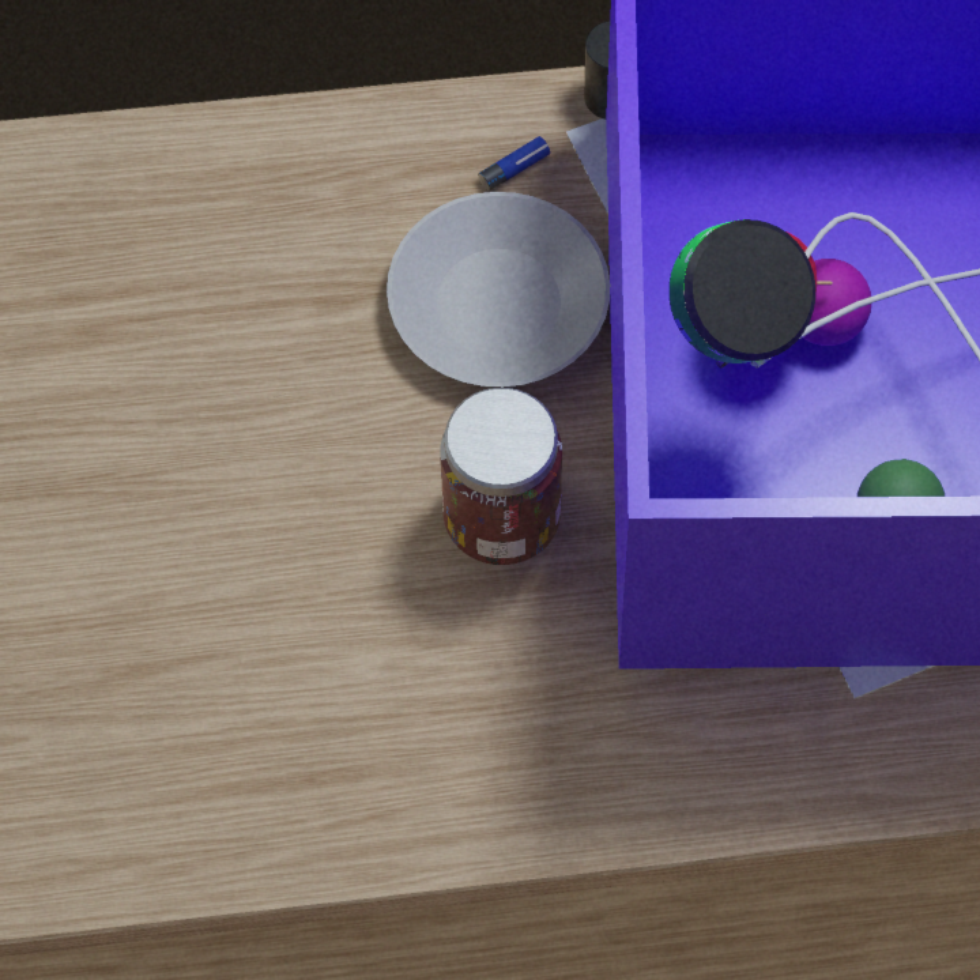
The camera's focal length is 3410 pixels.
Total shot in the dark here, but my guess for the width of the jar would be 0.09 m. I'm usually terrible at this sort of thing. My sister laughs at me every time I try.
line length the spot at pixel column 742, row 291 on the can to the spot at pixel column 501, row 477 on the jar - 0.18 m
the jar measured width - 0.07 m
